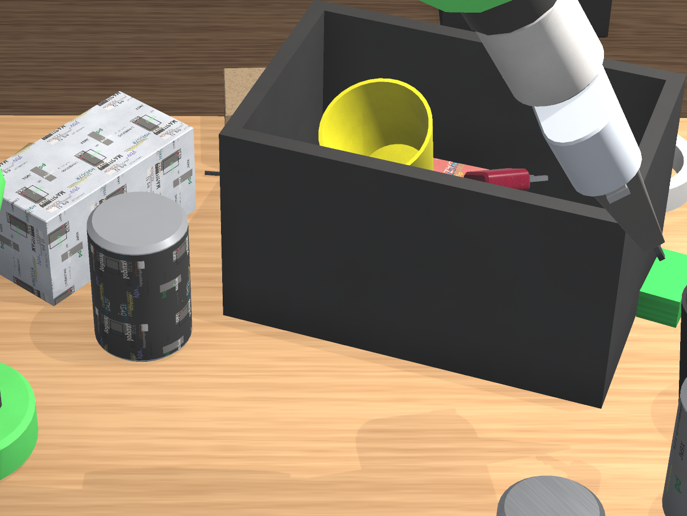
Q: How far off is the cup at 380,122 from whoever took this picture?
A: roughly 1519mm
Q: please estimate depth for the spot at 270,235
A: roughly 1457mm
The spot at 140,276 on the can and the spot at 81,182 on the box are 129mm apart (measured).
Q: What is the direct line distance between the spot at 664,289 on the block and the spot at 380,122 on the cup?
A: roughly 254mm
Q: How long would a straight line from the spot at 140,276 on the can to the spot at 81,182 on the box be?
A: 129mm
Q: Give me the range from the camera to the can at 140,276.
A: roughly 1424mm
